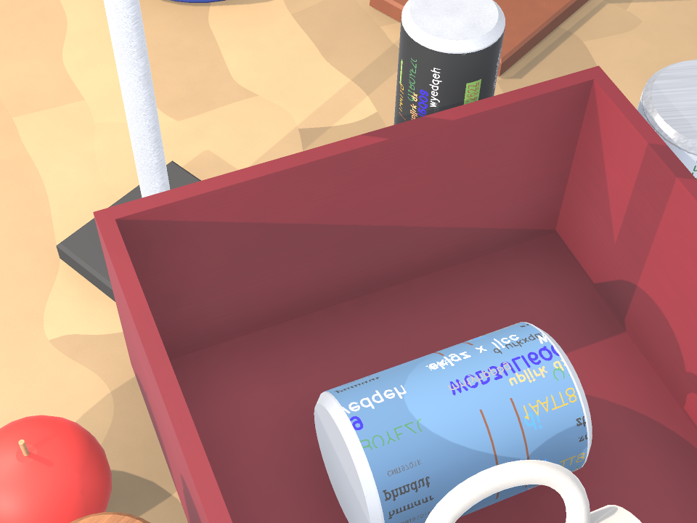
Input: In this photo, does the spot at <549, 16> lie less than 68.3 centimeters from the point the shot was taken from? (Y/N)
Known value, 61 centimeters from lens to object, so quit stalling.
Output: Y
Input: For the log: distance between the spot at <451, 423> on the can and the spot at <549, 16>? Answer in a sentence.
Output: I get 30.9 centimeters.
